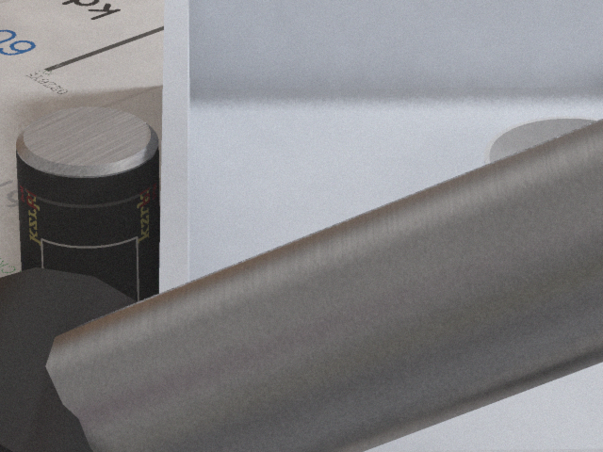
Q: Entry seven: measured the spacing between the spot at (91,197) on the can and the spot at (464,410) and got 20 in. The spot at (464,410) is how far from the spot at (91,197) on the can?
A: 20 in
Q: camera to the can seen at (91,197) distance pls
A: 53.2 in
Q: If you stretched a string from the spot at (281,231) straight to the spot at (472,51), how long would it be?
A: 8.1 in
